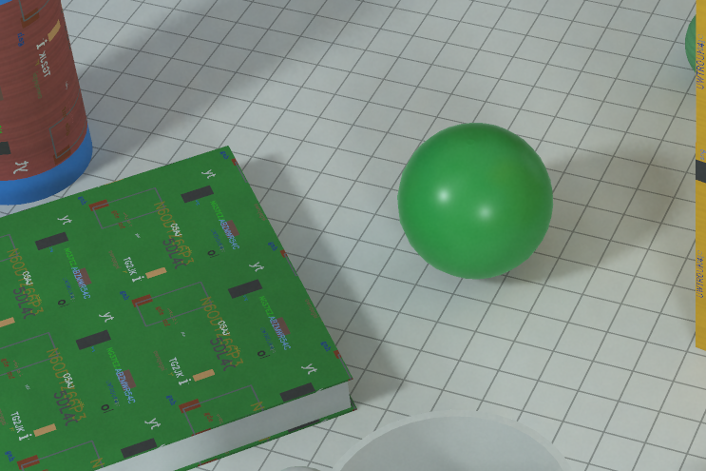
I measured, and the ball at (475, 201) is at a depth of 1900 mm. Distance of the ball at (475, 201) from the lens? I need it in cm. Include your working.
Distance from the camera ≈ 190.0 cm (as stated)
Answer: 190.0 cm
